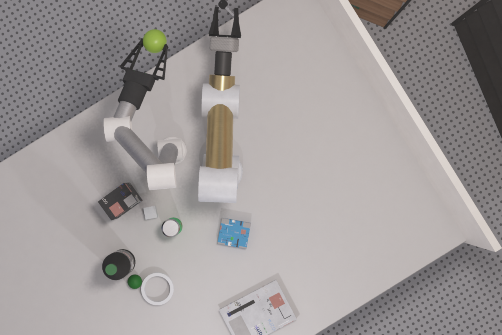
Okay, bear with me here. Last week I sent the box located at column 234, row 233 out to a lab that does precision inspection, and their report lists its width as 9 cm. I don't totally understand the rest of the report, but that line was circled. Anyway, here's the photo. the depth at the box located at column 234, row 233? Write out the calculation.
Real size = 9.0 cm (as stated)
Opposite edges: (219, 230), (248, 235)
Size in the image = √((248 - 219)² + (235 - 230)²) = 29 px
Focal length ≈ 1210 px
Distance = focal length × real size / size in the image = 1210 × 9.0 / 29 = 375.5 cm
